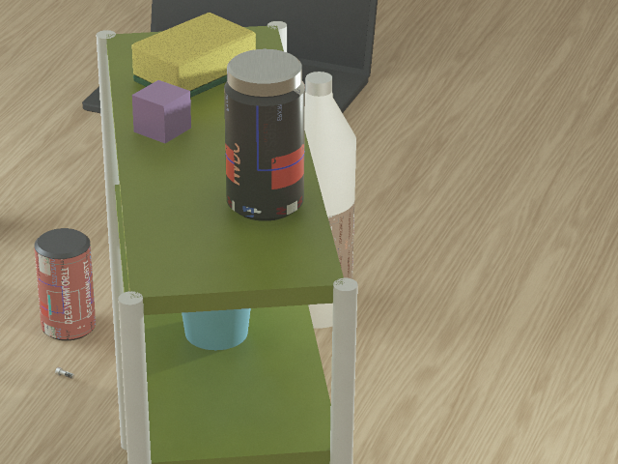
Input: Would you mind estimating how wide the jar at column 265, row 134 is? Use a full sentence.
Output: The jar at column 265, row 134 has a width of 0.06 m.
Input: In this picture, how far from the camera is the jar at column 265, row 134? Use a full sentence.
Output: Along the camera's viewing axis, the jar at column 265, row 134 is 1.5 m out.
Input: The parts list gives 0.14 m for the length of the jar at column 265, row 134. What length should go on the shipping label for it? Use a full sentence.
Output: The true length of the jar at column 265, row 134, not its pixel size, is 0.14 m.
